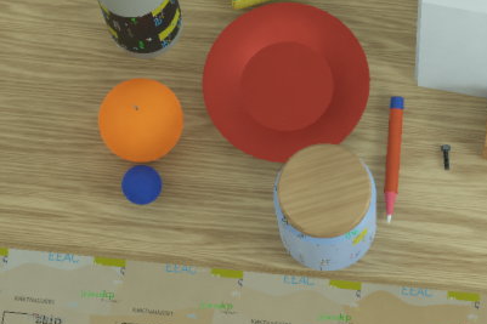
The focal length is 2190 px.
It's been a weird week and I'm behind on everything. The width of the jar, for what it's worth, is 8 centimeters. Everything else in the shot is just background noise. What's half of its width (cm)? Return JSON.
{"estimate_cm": 4}
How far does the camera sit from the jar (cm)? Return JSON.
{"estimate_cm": 172}
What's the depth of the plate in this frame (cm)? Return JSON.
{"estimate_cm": 187}
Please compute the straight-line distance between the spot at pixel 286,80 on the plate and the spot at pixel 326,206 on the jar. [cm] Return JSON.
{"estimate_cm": 19}
